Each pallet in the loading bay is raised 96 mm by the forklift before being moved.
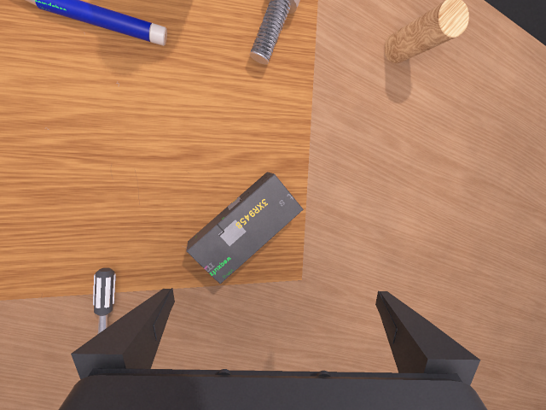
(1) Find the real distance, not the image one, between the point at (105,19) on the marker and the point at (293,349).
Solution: 385 mm
